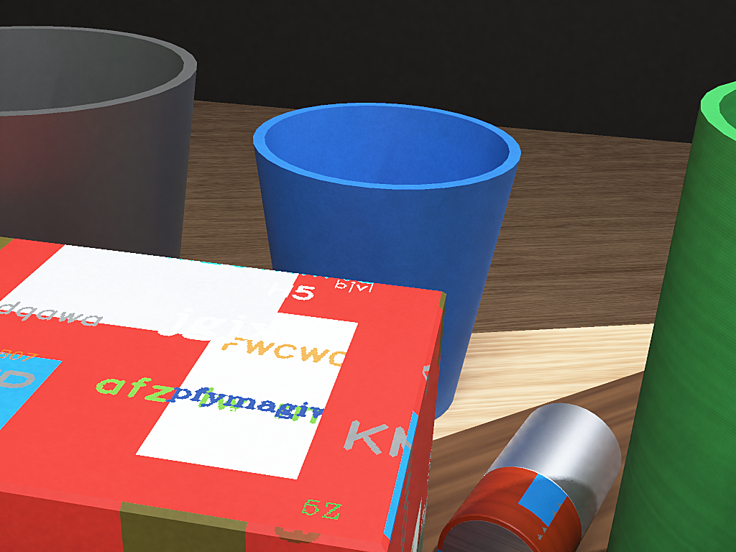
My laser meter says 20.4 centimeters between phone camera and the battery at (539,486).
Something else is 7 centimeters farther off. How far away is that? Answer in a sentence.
That would be 27.4 centimeters.
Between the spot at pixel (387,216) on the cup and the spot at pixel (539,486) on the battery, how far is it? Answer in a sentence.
The segment joining the spot at pixel (539,486) on the battery and the spot at pixel (387,216) on the cup has a length of 7 centimeters.
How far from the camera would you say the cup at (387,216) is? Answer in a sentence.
The cup at (387,216) has a depth from the camera of 22.3 centimeters.
